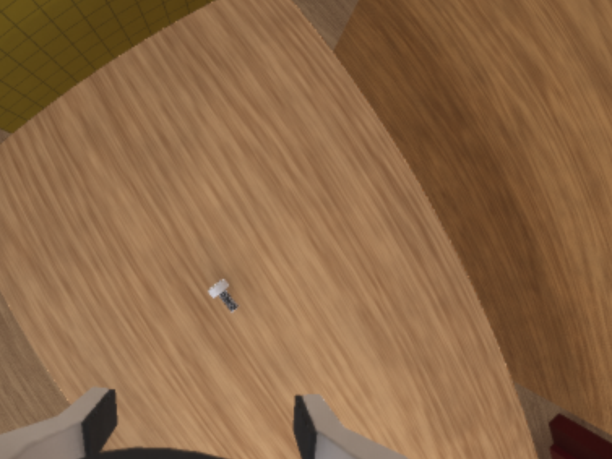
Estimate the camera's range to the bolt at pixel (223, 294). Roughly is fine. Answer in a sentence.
I'd say 16 in.
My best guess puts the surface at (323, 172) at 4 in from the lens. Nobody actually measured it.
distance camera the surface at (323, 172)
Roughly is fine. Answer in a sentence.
I'd estimate 18 in.
